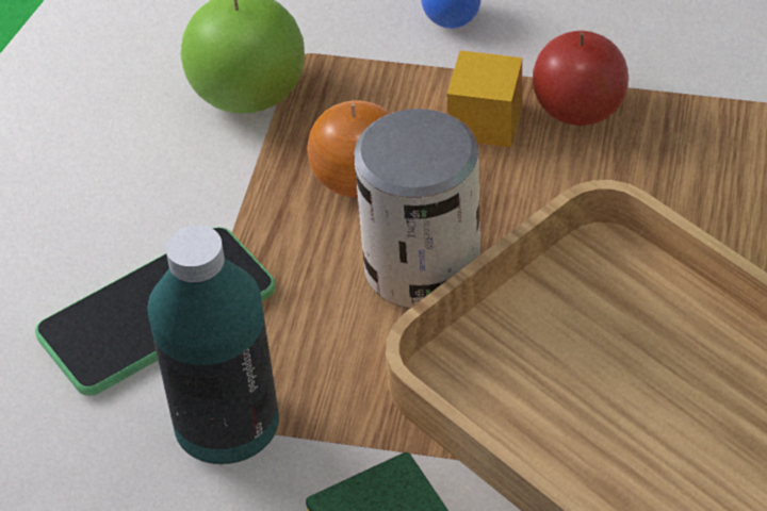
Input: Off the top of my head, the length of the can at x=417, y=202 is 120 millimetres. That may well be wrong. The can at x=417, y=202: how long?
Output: 118 millimetres.
